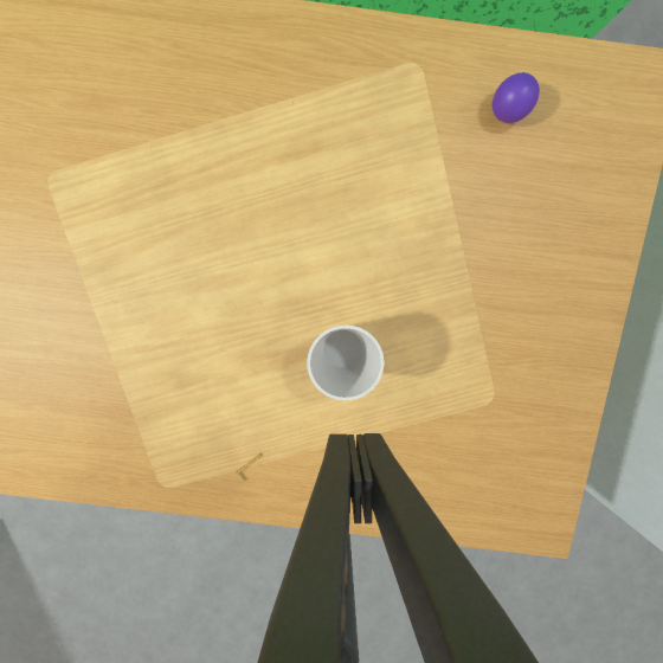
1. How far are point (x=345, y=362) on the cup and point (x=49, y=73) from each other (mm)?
approximately 455 mm
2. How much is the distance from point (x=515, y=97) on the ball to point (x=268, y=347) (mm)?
approximately 365 mm
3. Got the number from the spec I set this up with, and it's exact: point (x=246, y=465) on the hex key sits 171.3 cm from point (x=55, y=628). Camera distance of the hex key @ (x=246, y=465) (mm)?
approximately 412 mm
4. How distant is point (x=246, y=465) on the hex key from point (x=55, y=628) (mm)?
1713 mm
